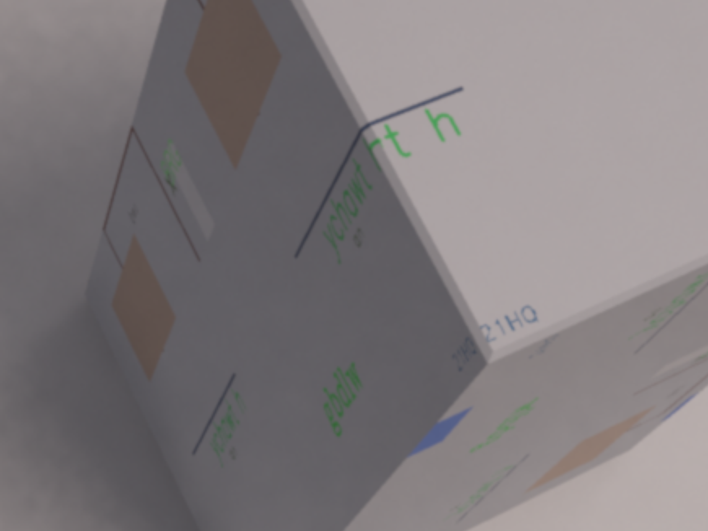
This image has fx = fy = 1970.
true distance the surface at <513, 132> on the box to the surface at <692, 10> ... 2.7 cm
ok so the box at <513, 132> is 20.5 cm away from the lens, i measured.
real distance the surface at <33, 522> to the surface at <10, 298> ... 3.8 cm
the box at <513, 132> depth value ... 20.5 cm
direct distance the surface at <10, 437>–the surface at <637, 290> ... 15 cm
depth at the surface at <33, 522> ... 31.9 cm
